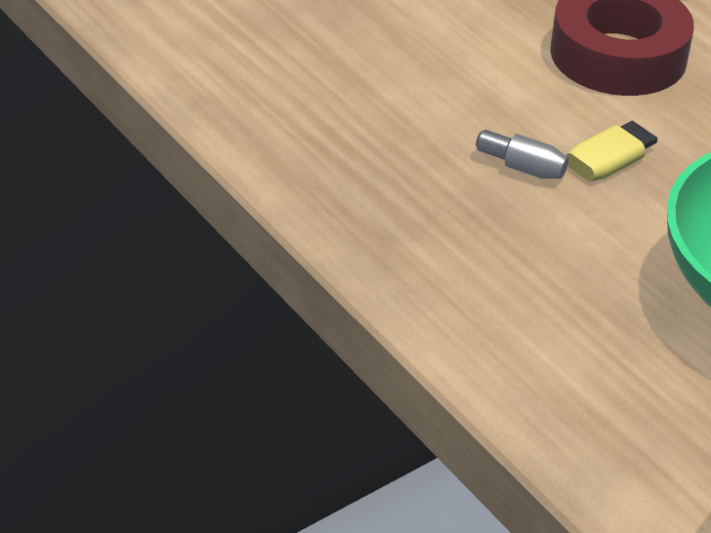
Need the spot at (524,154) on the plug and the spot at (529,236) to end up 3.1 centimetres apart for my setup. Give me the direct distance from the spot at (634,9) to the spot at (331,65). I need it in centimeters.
13.3 cm.
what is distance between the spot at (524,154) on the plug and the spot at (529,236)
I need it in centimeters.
3.7 cm.
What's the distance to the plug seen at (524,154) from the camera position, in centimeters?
66.6 cm.
